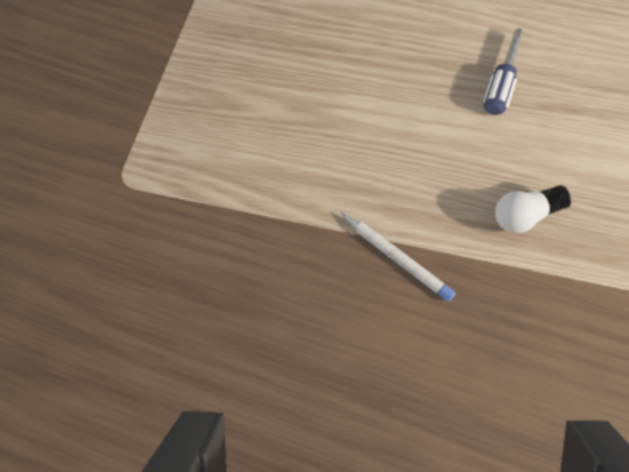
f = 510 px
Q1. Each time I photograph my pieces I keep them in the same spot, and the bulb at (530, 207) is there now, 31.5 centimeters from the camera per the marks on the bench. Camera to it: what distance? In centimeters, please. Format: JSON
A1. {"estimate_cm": 31.5}

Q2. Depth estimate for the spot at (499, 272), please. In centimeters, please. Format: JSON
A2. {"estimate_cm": 32.9}

